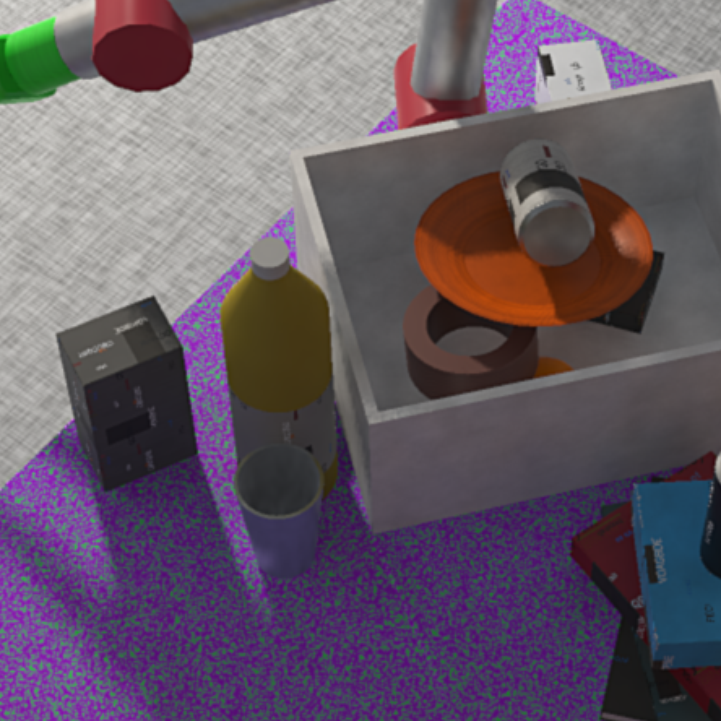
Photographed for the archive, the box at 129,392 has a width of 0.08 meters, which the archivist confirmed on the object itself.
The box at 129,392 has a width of 0.08 meters.
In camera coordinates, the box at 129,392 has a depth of 1.49 meters.
